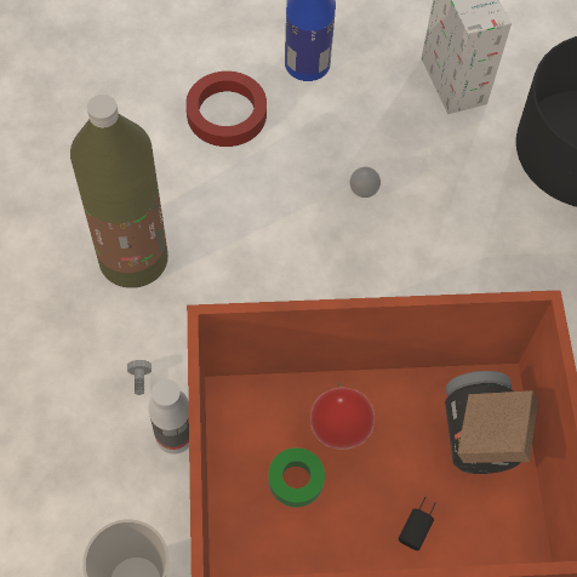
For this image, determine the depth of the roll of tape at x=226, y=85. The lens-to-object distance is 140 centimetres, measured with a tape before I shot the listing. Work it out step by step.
Distance = 140.0 cm, as given
No estimate is needed, so the answer is 140.0 cm.
